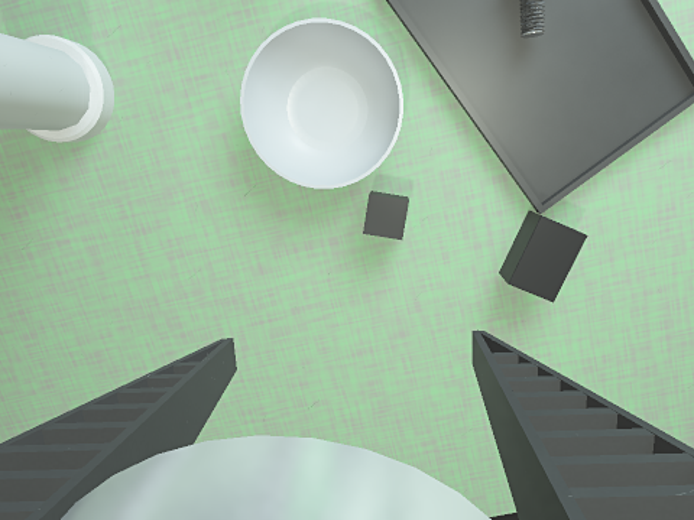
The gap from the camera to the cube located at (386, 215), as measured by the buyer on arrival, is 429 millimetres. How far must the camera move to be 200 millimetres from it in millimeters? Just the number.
229

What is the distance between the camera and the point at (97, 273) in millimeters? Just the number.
508

